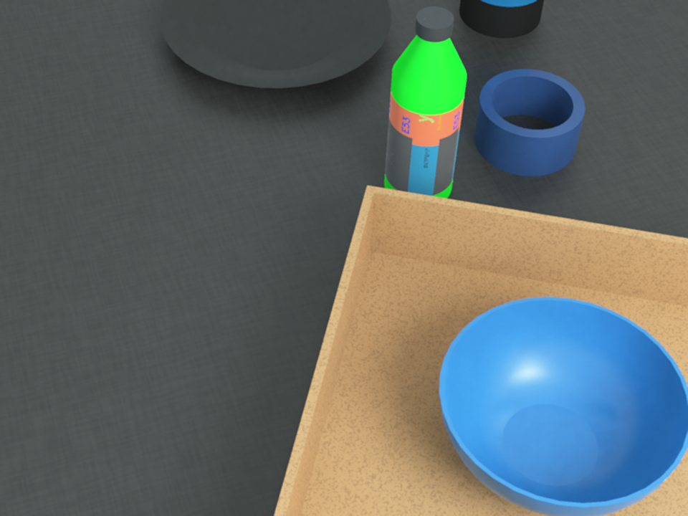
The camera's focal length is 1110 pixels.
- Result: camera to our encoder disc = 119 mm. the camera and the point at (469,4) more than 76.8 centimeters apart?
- yep
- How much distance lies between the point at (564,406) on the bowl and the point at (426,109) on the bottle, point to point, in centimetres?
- 26.4 centimeters
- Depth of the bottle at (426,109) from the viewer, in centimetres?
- 91.3 centimeters
